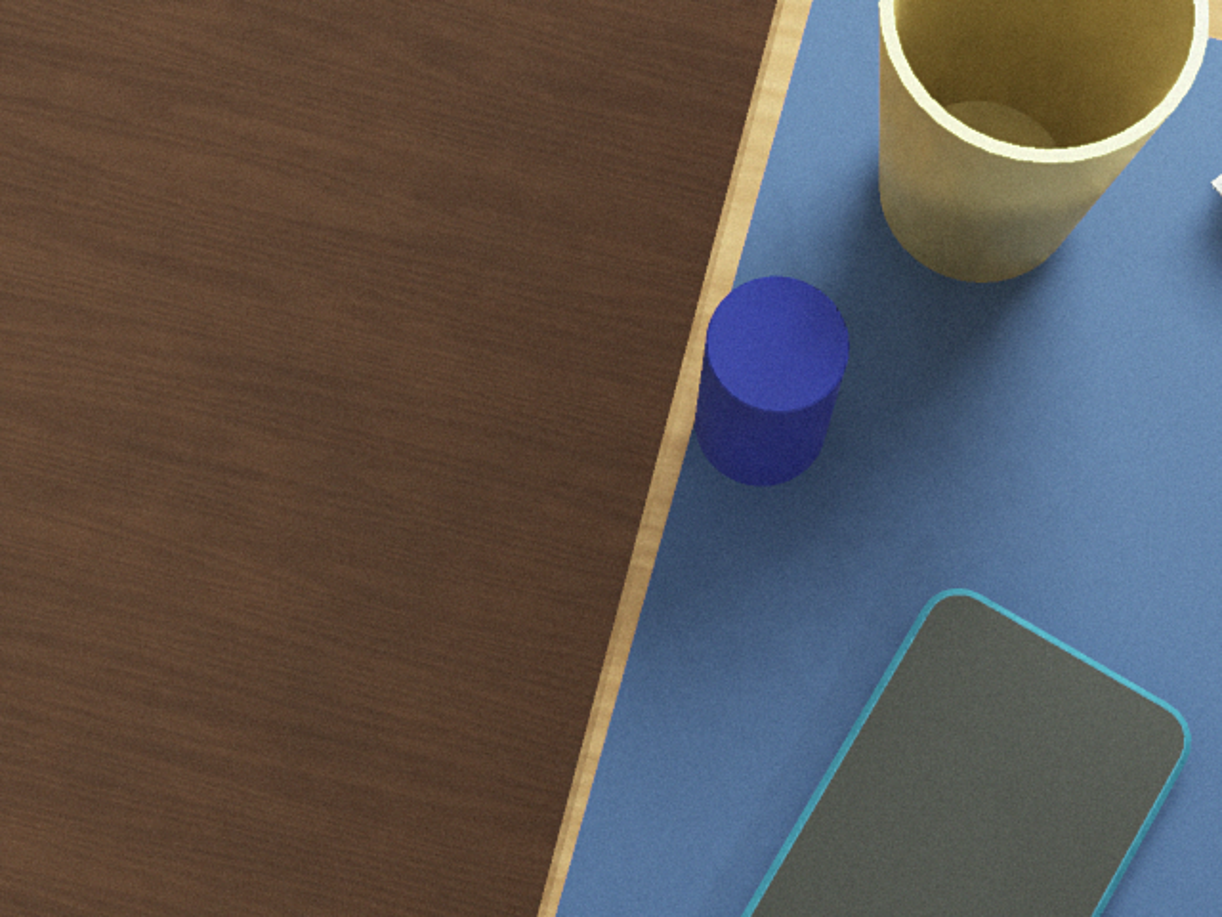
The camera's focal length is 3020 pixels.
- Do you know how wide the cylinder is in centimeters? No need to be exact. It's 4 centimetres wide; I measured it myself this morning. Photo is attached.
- 4 centimetres
